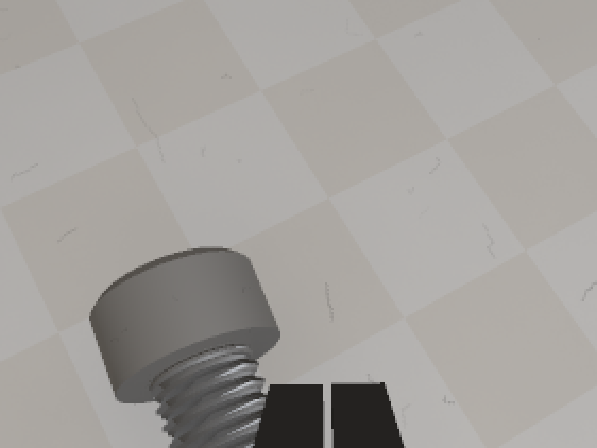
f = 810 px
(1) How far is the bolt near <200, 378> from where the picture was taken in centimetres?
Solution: 13.5 centimetres
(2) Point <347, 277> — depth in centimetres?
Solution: 16.9 centimetres
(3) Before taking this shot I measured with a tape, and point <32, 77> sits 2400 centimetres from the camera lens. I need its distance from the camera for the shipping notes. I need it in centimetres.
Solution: About 18.6 centimetres, going by the photo. Is 2400 centimetres a typo?
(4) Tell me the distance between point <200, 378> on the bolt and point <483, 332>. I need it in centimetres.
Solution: 6.2 centimetres
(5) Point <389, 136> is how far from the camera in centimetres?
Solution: 18.3 centimetres
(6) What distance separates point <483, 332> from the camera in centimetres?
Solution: 16.5 centimetres
